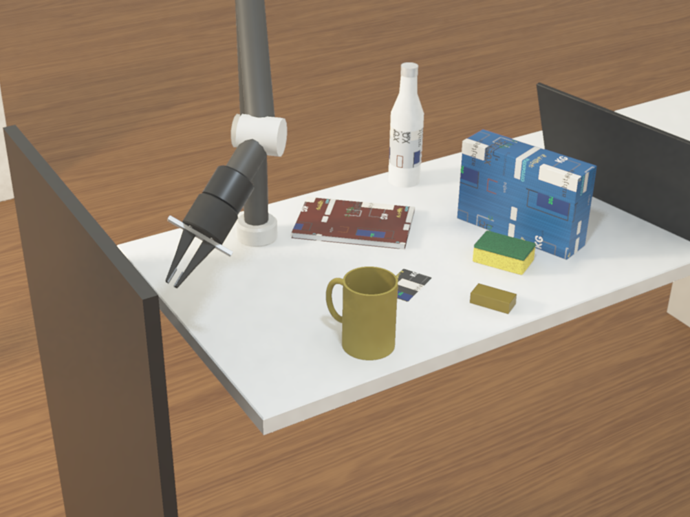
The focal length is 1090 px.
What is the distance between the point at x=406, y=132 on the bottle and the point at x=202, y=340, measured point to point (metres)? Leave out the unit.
0.61

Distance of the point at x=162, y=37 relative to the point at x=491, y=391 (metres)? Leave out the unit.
2.63

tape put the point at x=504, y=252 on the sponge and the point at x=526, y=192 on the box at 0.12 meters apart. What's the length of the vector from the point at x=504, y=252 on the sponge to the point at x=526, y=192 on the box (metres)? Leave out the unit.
0.12

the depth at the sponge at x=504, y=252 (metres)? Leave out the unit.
1.83

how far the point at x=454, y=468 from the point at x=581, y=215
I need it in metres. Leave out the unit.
0.76

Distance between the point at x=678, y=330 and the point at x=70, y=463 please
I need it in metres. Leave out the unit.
1.64

